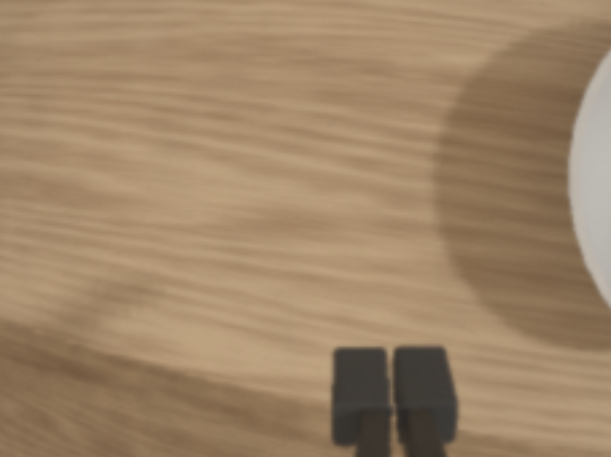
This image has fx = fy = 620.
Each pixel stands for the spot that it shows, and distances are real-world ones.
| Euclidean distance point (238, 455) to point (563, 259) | 88.3 centimetres |
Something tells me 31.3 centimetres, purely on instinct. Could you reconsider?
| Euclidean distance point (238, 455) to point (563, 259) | 88.3 centimetres |
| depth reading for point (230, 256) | 24.9 centimetres |
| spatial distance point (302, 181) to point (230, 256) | 4.3 centimetres |
